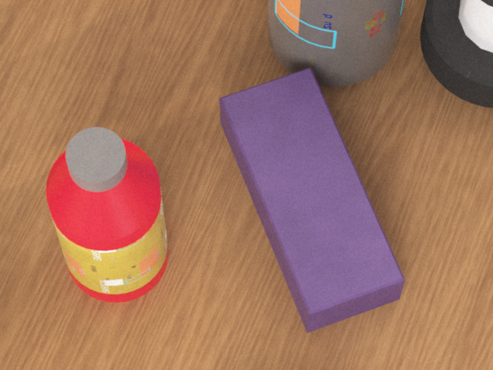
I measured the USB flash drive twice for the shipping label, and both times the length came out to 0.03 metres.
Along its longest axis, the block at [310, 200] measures 0.15 metres.
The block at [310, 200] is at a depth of 0.87 metres.
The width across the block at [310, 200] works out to 0.06 metres.
